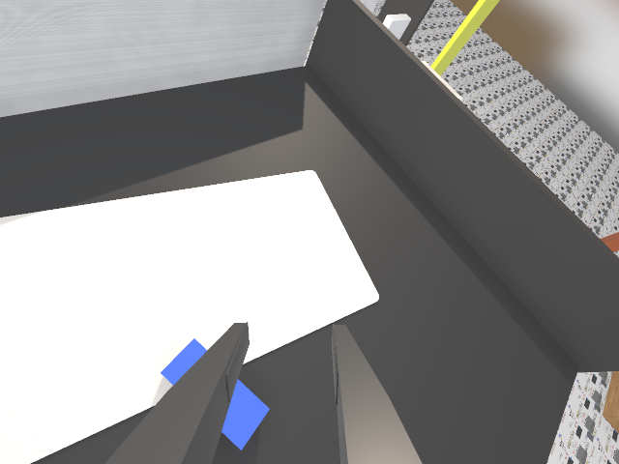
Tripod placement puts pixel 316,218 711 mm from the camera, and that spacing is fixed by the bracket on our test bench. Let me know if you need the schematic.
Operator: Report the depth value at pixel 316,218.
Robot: The camera is separated from pixel 316,218 by 711 mm.
